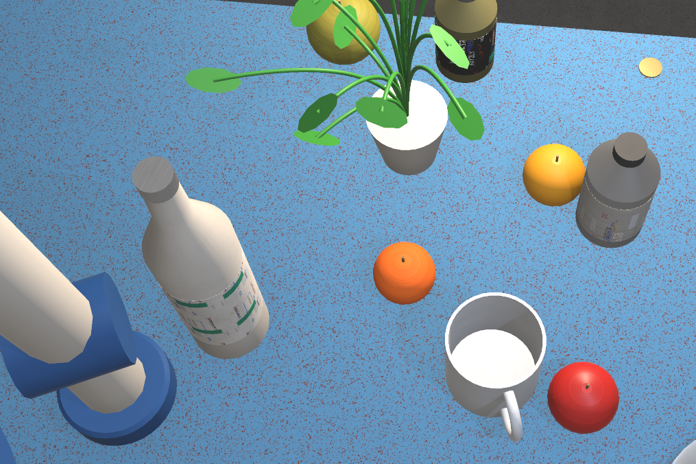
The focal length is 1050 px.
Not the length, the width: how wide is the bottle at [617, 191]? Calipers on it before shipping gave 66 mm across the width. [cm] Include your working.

Actual span = 6.6 cm, as given
Answer: 6.6 cm
